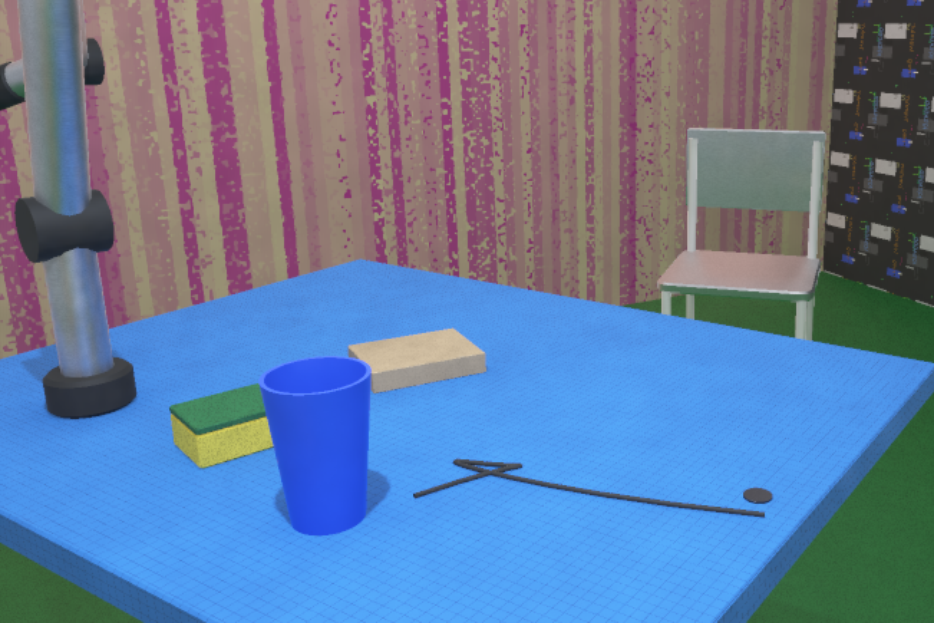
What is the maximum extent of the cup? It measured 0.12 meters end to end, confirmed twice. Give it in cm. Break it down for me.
True span = 12.0 cm (given)
Answer: 12.0 cm
